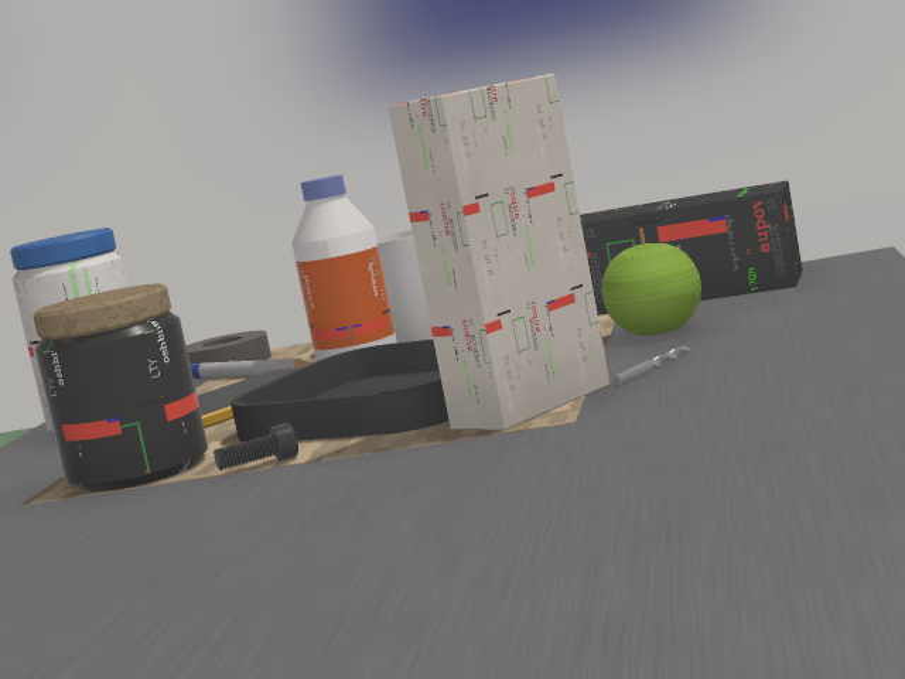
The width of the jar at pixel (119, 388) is 7.8 centimeters.
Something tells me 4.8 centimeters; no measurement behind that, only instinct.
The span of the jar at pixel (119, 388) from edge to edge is 7.8 centimeters.
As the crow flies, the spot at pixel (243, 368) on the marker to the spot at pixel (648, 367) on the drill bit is 36.7 centimeters.
